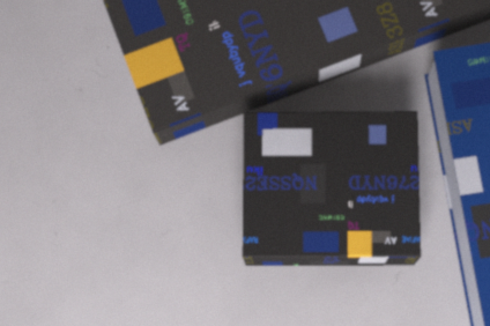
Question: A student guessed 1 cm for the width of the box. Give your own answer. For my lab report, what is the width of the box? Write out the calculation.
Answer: Distance ~ 42.5 cm
Endpoints: (243, 188), (418, 188)
Apparent size = 418 - 243 = 175 px
Focal length ~ 840 px
Physical size = distance * apparent size / focal length = 42.5 * 175 / 840 = 8.9 cm
